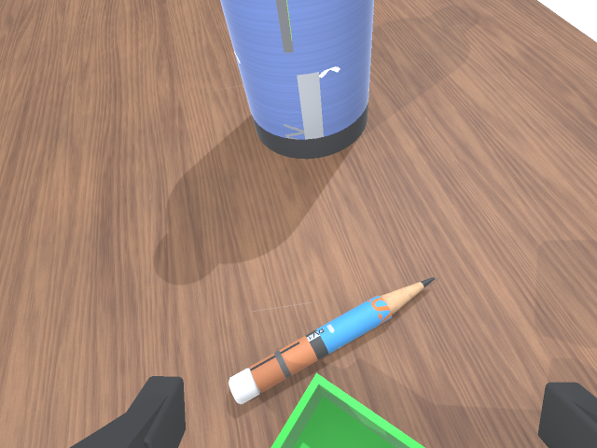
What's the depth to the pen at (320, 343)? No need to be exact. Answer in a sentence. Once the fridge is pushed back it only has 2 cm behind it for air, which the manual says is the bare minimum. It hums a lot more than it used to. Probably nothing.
The range from the camera to the pen at (320, 343) is 14 cm.
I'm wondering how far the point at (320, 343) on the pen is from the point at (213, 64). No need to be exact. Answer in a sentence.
Taking depth into account, the point at (320, 343) on the pen and the point at (213, 64) are 22 cm apart.
